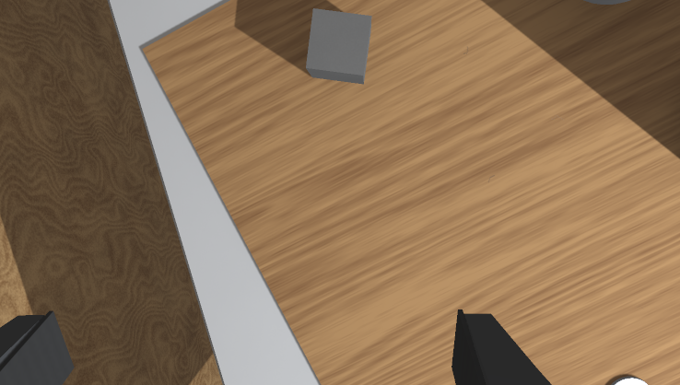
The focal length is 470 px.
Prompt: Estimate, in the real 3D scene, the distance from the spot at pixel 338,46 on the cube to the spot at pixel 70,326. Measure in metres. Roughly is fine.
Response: Roughly 0.48 m

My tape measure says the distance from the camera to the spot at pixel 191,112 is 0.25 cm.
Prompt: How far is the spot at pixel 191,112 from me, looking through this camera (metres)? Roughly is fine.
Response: Roughly 0.25 m. The 0.25 cm figure must have the wrong number or unit.

